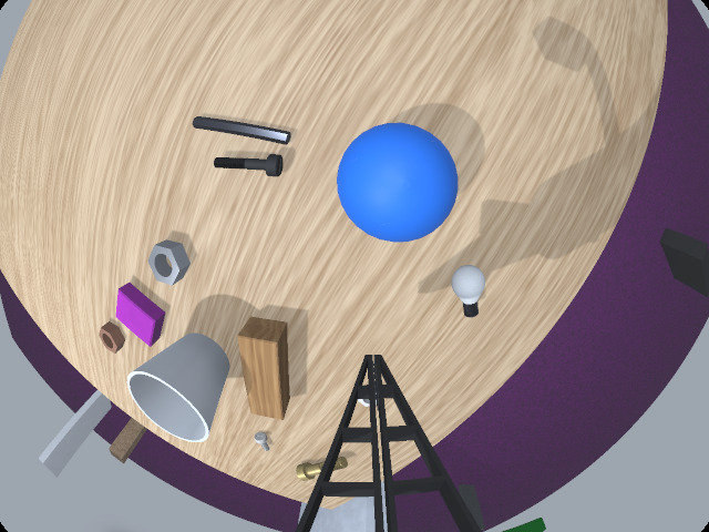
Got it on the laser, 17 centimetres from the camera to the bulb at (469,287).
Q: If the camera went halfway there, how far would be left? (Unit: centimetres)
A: 8.5 cm
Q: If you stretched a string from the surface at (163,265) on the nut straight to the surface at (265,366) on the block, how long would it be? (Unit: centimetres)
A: 12.2 cm
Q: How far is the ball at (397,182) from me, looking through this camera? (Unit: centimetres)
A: 11.1 cm
